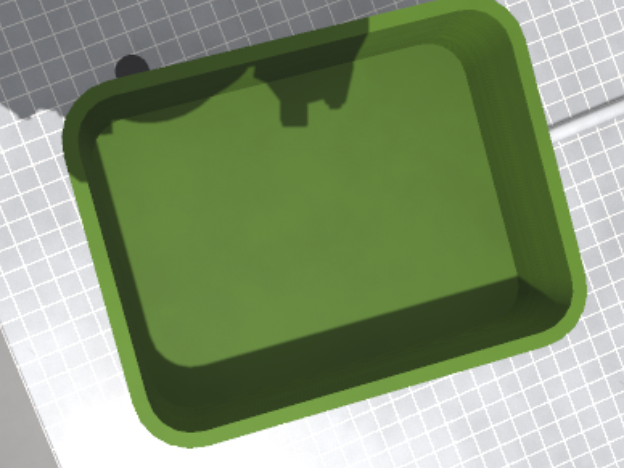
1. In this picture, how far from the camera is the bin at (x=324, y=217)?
Approx. 447 mm
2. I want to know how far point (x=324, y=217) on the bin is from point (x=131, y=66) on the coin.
Approx. 135 mm
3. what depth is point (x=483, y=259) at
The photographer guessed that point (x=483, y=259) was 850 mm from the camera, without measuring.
Approx. 462 mm
